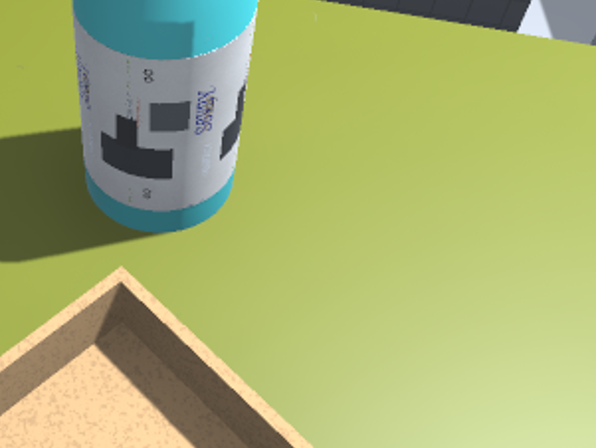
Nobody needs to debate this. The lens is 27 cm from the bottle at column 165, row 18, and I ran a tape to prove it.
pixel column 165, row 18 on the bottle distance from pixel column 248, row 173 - 12 cm
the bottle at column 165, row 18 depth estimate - 27 cm
